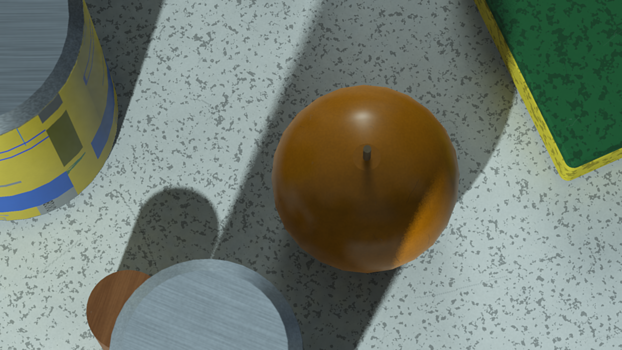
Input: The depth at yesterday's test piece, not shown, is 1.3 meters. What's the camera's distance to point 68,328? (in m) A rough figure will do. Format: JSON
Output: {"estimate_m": 0.7}
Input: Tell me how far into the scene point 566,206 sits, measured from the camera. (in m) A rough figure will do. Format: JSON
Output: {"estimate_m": 0.71}
